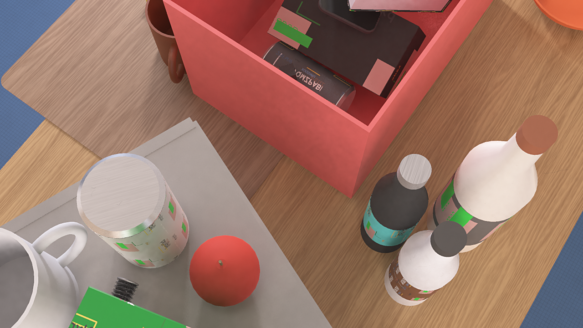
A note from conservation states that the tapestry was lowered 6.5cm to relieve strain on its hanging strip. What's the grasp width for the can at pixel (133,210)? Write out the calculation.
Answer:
Depth ≈ 48.4 cm
Endpoints: (107, 243), (163, 177)
Span in the image = √((163 - 107)² + (243 - 177)²) = 87 px
Focal length ≈ 650 px
Real span = depth · span in the image / focal length = 48.4 · 87 / 650 = 6.5 cm
